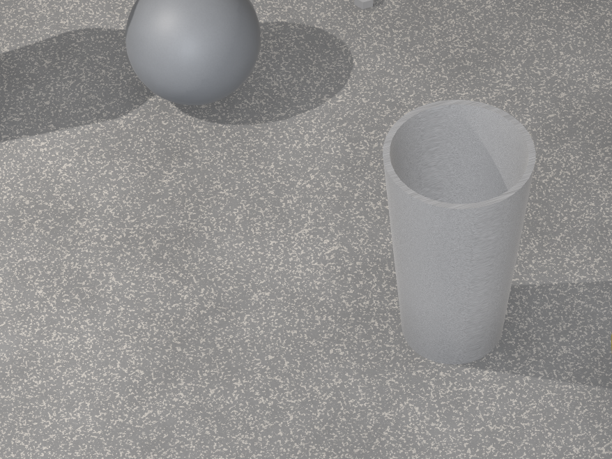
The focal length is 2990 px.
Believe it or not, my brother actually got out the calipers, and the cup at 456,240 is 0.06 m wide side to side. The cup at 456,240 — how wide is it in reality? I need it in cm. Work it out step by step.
True size ≈ 6.0 cm, as given
There's nothing to calculate: the width is 6.0 cm.
